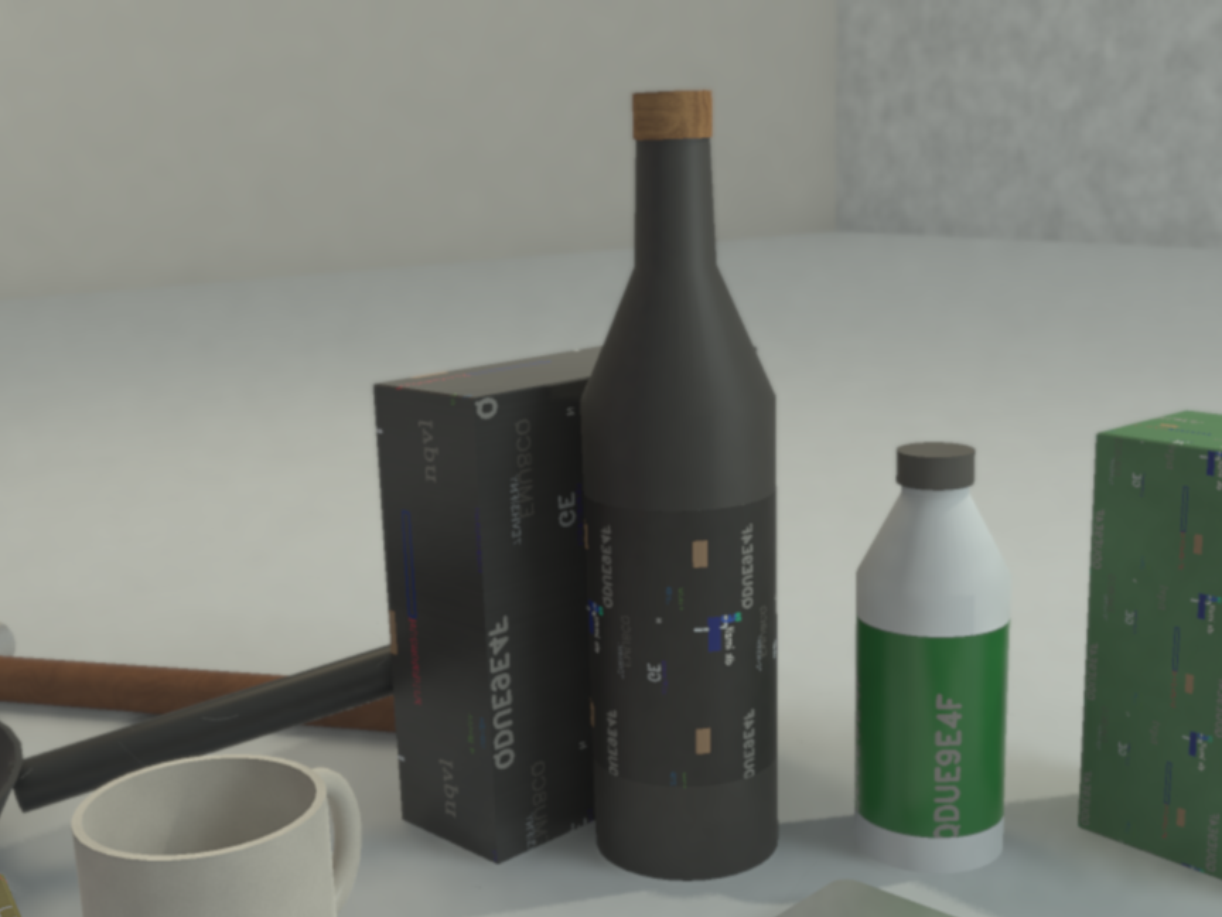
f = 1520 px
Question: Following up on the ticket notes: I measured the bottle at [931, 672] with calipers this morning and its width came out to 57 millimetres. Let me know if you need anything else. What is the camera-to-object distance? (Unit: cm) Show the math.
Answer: Real size = 5.7 cm (from the question)
Opposite edges: (856, 656), (1009, 658)
Apparent size = sqrt((1009 - 856)**2 + (658 - 656)**2) = 153 px
Distance from the camera = focal length * real size / apparent size = 1520 * 5.7 / 153 = 56.6 cm
